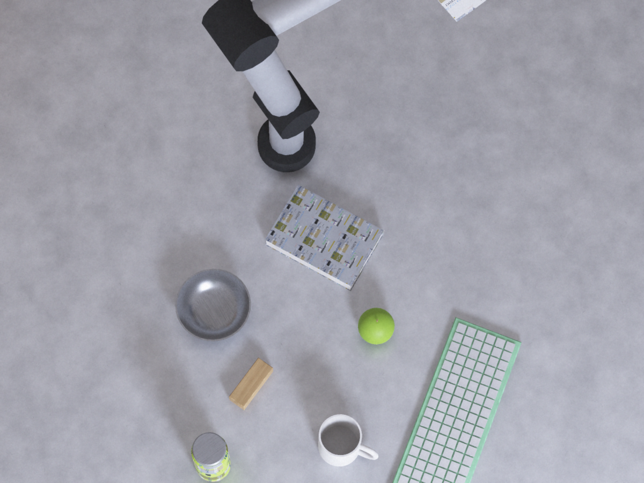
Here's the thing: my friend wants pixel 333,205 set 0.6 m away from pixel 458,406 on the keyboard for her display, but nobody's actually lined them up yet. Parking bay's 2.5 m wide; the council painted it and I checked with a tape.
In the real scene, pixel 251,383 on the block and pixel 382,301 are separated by 0.3 m, point to point.
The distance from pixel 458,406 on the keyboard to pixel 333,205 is 0.4 m.
